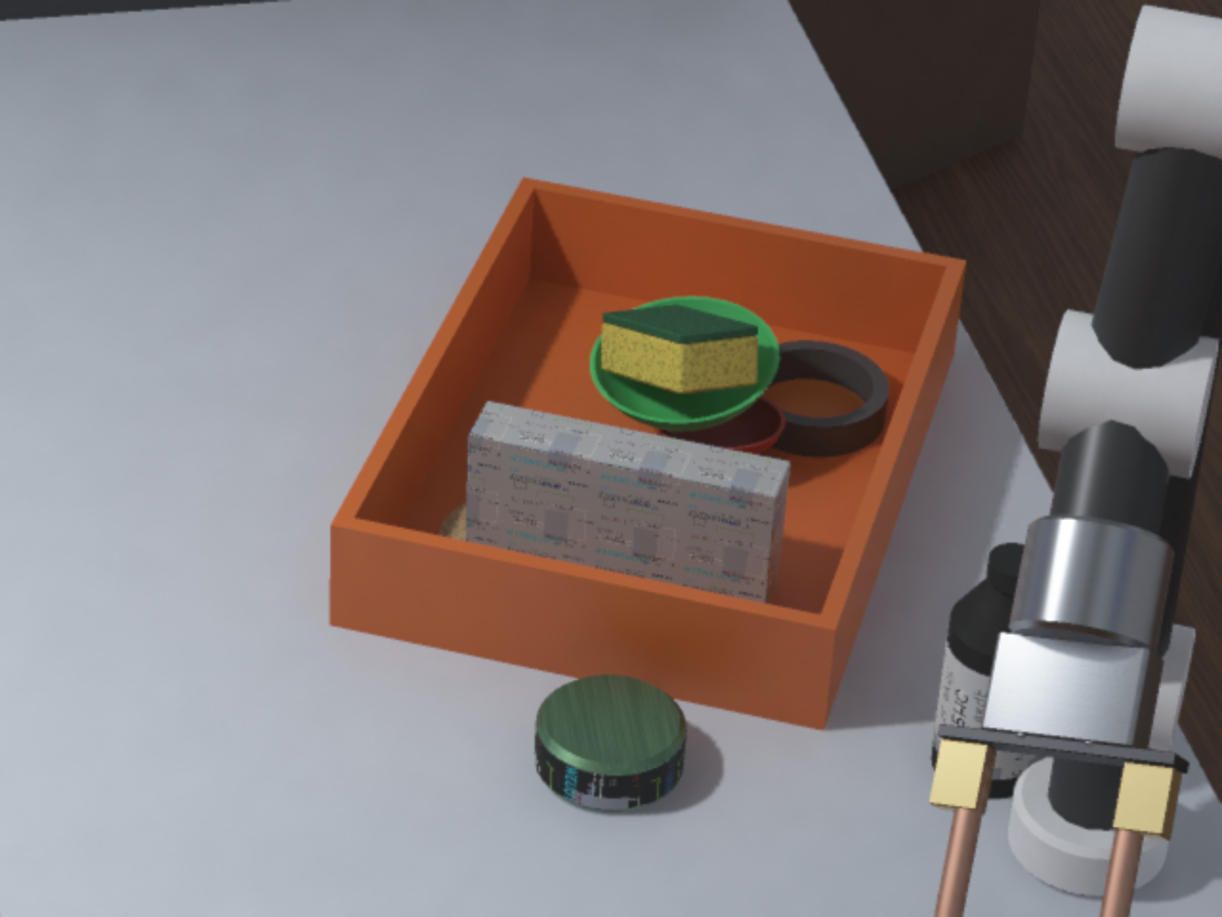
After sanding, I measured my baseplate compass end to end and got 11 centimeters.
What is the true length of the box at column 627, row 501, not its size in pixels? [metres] 0.19
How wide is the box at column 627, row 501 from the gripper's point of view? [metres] 0.09
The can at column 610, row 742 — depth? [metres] 2.06
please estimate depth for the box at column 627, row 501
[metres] 2.18
